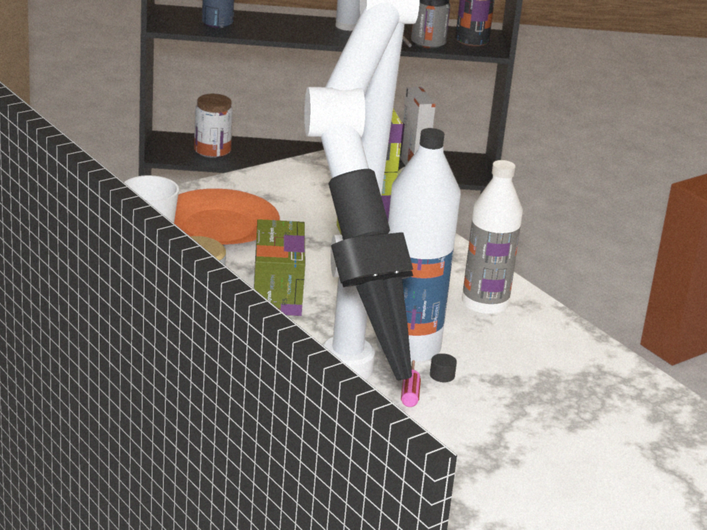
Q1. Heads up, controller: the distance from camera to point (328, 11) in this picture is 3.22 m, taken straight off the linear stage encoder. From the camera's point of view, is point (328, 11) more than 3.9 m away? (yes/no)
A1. no

